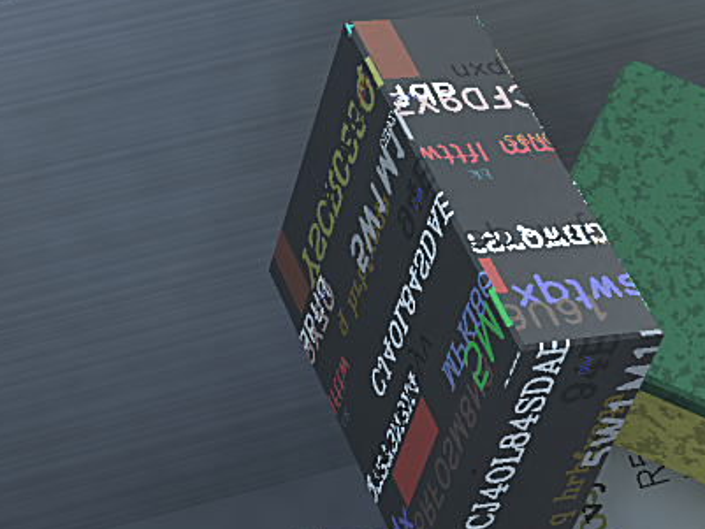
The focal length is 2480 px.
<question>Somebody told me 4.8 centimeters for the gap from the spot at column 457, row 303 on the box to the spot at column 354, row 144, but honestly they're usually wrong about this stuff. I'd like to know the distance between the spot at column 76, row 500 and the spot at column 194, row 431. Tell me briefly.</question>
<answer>I'd say 3.7 centimeters.</answer>
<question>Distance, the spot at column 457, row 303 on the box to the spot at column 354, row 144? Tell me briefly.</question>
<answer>Looks like 5 centimeters.</answer>
